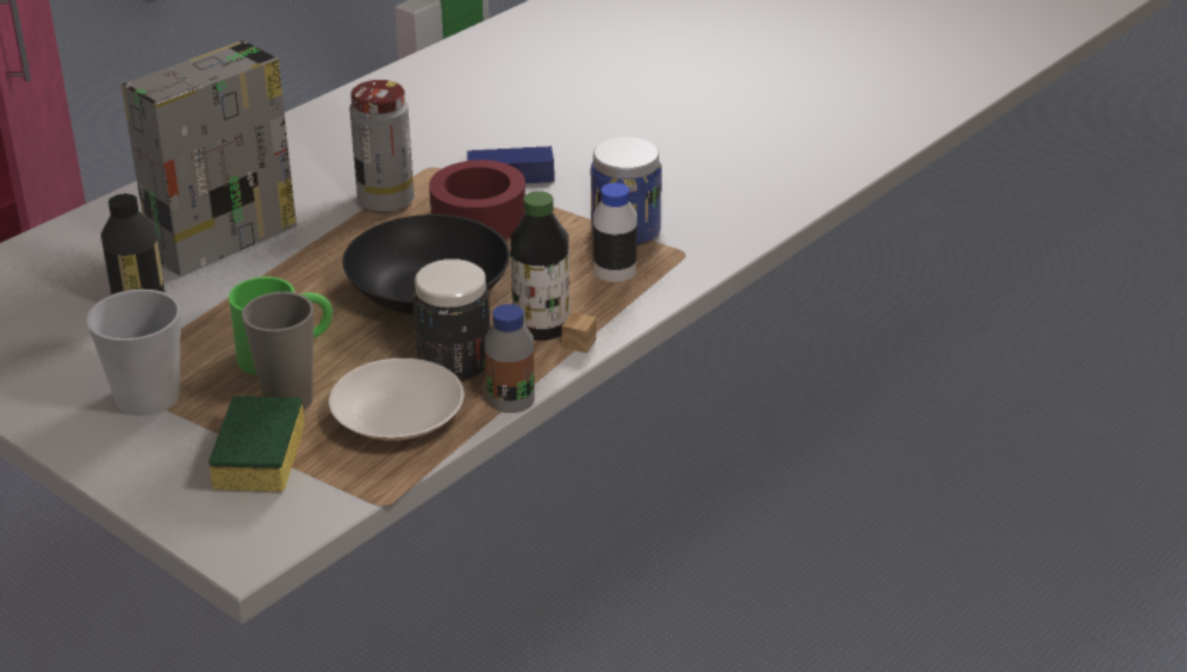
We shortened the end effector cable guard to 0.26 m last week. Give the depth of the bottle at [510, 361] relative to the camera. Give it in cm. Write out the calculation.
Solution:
Physical size ≈ 4.5 cm
Endpoints: (487, 359), (533, 357)
Apparent size = √((533 − 487)² + (359 − 357)²) = 46 px
Focal length ≈ 1870 px
Depth = focal length × physical size ÷ apparent size = 1870 × 4.5 ÷ 46 = 182.9 cm
